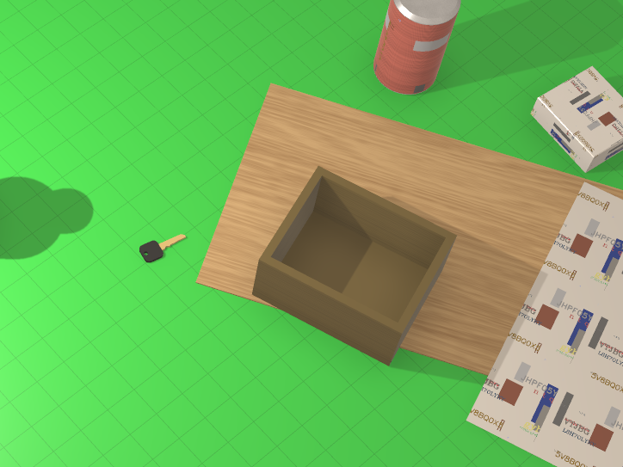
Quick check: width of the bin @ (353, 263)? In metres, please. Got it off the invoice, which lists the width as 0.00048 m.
0.00048 m can't be right. It looks like about 0.15 m.
